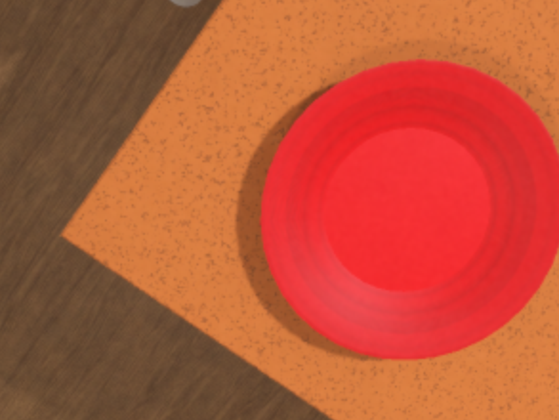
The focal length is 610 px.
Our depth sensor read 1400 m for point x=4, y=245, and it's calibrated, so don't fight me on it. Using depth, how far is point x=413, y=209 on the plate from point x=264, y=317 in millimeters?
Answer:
approx. 130 mm
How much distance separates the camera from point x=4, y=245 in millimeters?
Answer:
1400 m can't be right. It looks like about 1387 mm.
